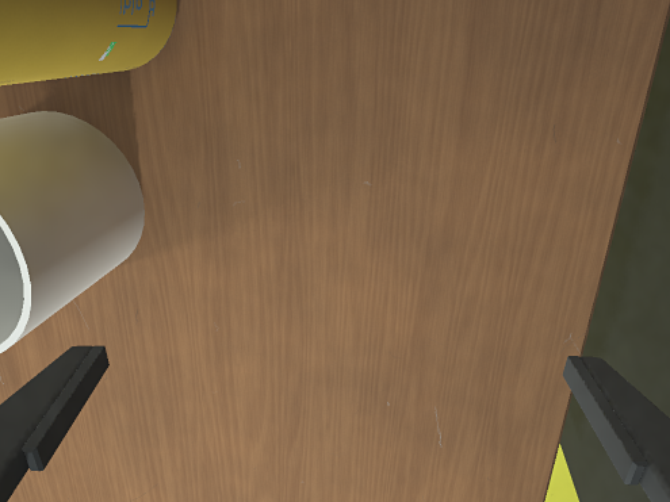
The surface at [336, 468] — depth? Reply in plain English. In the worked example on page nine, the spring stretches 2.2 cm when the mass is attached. The distance between the lens and the surface at [336, 468] is 30.8 cm.
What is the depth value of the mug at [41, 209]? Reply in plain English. The mug at [41, 209] has a depth from the camera of 19 cm.
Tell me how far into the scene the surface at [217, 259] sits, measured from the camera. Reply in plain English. The surface at [217, 259] has a depth from the camera of 26.2 cm.
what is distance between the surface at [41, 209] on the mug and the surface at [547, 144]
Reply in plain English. Between the surface at [41, 209] on the mug and the surface at [547, 144], the distance is 20.8 cm.
